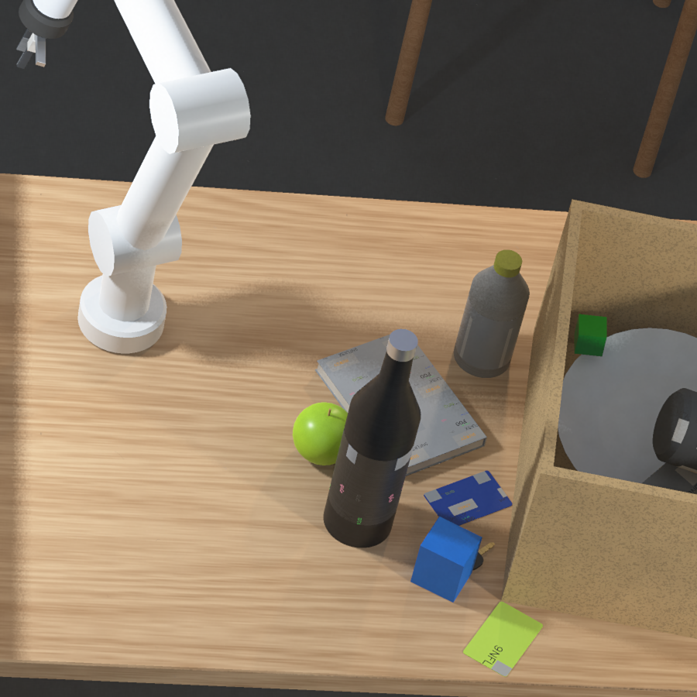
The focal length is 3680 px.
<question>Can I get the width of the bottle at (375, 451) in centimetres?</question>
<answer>The bottle at (375, 451): about 7cm.</answer>
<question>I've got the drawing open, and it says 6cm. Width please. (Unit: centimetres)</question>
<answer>It's 6cm, as stated.</answer>
